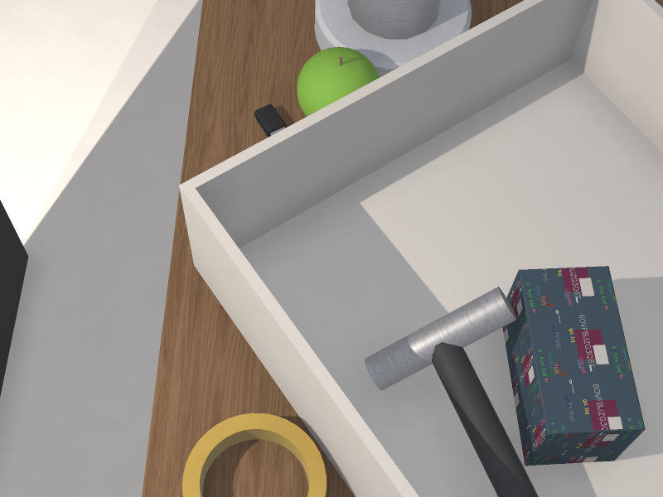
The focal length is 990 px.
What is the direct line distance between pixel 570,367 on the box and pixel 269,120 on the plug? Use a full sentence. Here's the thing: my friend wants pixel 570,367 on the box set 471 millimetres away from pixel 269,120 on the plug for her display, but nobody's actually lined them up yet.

As the crow flies, pixel 570,367 on the box to pixel 269,120 on the plug is 336 millimetres.

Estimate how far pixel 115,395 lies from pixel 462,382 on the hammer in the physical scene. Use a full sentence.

The Euclidean distance from pixel 462,382 on the hammer to pixel 115,395 measures 910 millimetres.

